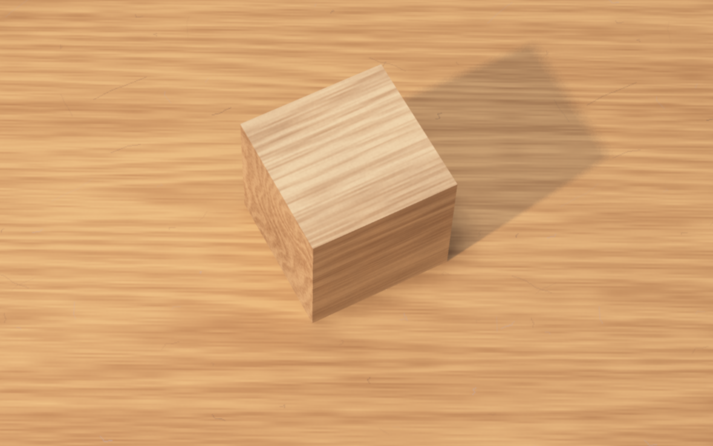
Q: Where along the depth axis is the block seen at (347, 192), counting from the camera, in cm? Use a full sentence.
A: The camera is separated from the block seen at (347, 192) by 52.3 cm.
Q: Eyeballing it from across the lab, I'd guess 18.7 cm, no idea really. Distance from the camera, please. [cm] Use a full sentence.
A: The range from the camera to the block seen at (347, 192) is 52.3 cm.
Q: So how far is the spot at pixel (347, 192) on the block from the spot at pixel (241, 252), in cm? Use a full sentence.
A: As the crow flies, the spot at pixel (347, 192) on the block to the spot at pixel (241, 252) is 5.4 cm.
